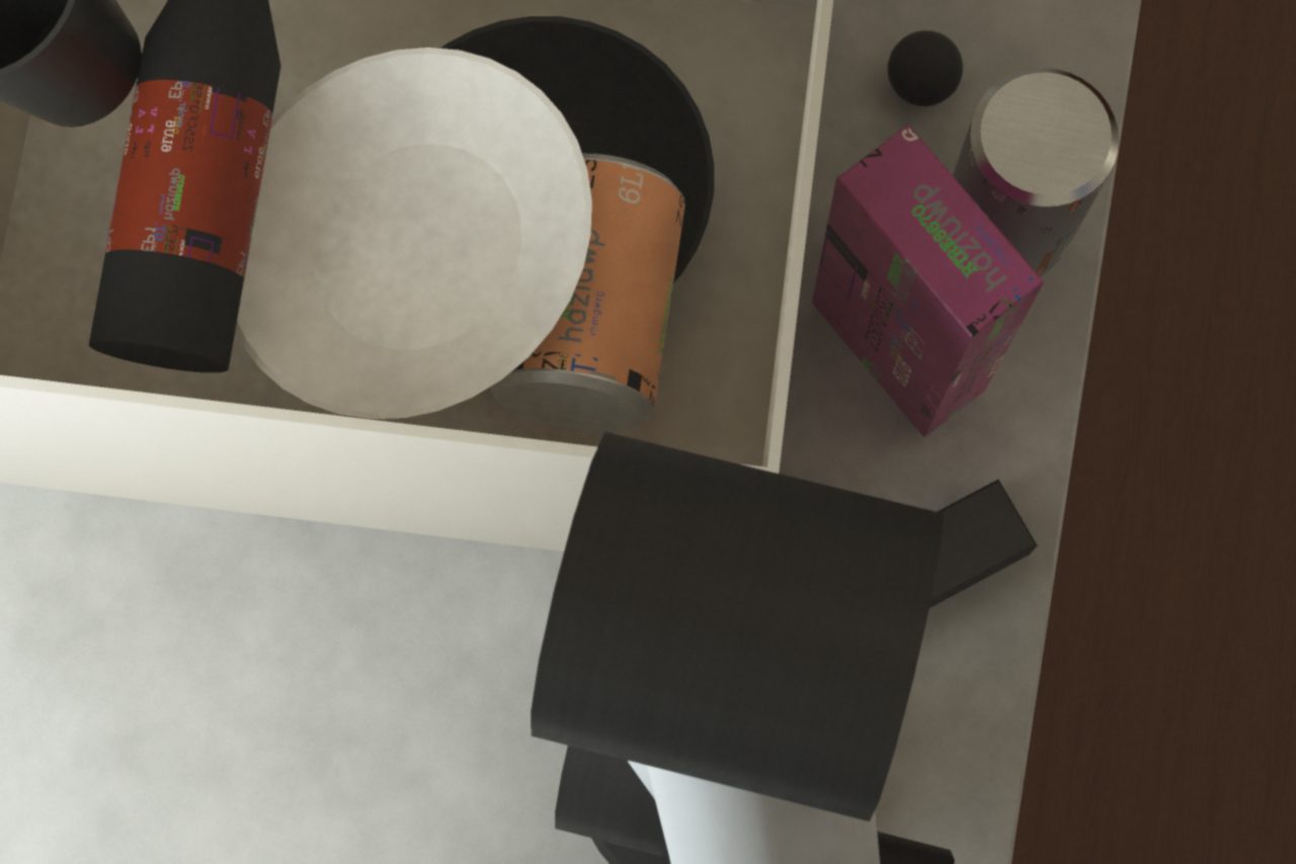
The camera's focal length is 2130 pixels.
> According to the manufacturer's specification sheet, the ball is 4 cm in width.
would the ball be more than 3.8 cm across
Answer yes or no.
yes
